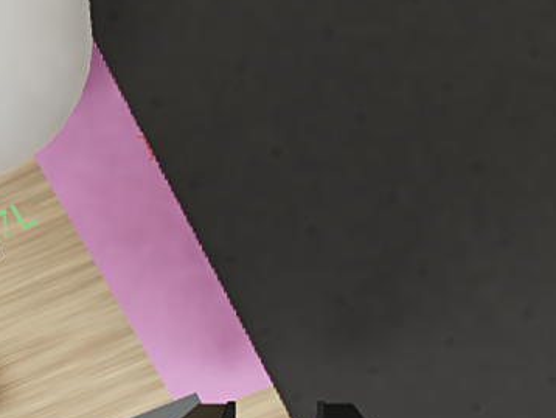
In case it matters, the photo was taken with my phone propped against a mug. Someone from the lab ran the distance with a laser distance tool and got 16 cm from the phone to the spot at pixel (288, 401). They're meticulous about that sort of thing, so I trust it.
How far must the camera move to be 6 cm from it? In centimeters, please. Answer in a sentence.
That comes to 10 cm.
